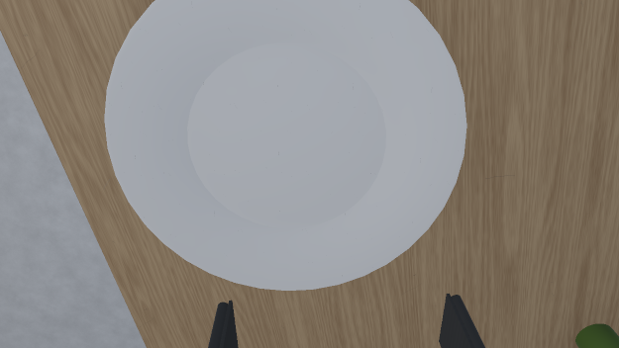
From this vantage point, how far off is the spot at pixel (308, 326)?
41.4 centimetres.
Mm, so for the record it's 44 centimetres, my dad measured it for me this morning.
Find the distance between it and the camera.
44 centimetres.
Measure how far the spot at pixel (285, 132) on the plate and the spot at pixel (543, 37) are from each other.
20.5 centimetres.
